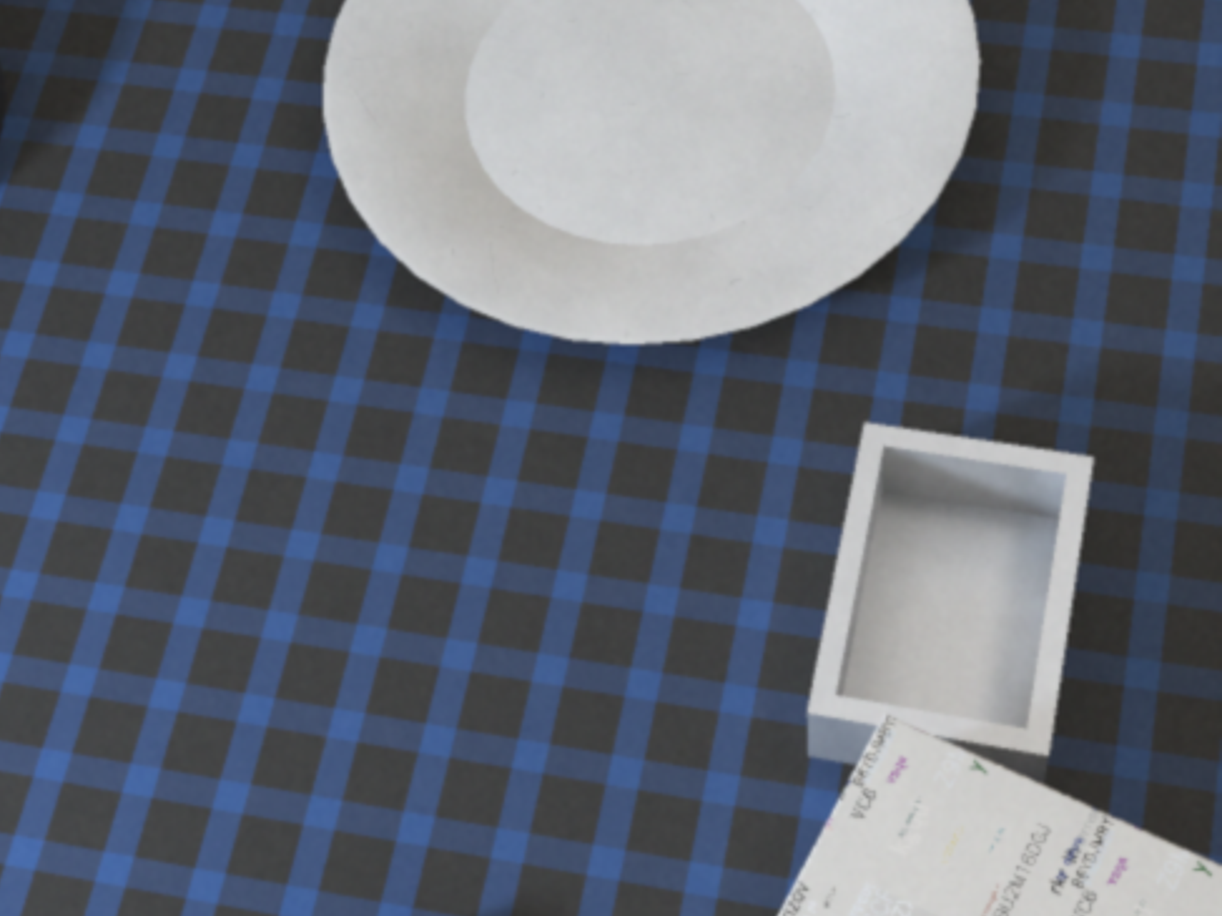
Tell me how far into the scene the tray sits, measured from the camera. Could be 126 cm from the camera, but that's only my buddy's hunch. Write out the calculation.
Physical span ≈ 6.7 cm
Edges: (834, 589), (1067, 624)
Apparent span = √((1067 − 834)² + (624 − 589)²) = 236 px
Focal length ≈ 2720 px
Distance = focal length × physical span ÷ apparent span = 2720 × 6.7 ÷ 236 = 77.2 cm
